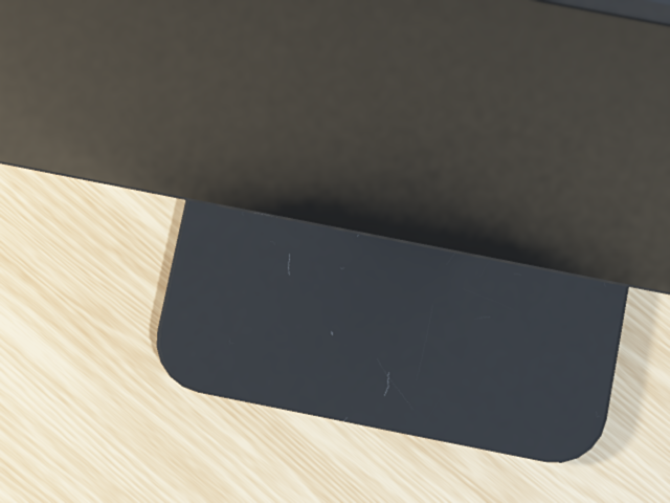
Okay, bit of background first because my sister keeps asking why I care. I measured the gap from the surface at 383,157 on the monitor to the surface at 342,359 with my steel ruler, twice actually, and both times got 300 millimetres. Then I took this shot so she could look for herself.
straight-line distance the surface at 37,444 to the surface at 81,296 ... 95 millimetres.
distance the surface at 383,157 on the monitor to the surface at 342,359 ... 300 millimetres.
